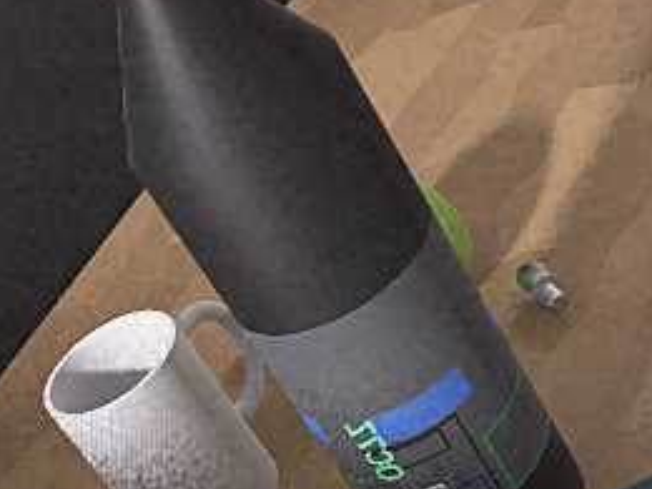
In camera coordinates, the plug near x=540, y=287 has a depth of 83 centimetres.
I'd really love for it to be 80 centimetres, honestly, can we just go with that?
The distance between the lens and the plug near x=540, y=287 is 83 centimetres.
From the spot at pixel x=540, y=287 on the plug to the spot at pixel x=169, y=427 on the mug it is 20 centimetres.
